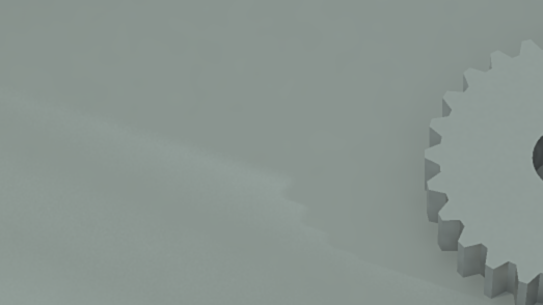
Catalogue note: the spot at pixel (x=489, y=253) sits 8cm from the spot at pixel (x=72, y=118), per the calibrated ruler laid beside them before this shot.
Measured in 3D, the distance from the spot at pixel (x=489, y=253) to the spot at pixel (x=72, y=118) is 8cm.
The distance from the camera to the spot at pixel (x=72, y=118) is 33.6cm.
